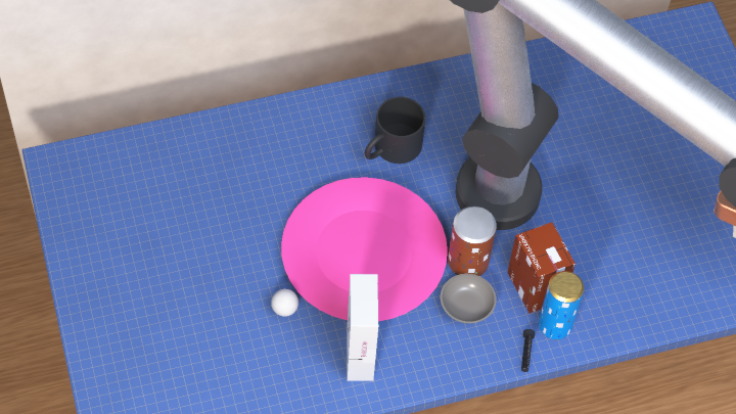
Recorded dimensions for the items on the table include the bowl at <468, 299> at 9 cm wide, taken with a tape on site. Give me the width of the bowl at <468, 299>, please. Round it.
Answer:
9 cm
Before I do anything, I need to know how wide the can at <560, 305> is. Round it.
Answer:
5 cm
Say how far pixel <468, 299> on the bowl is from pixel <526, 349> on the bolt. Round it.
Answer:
13 cm
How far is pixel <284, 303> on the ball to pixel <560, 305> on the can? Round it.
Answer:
45 cm
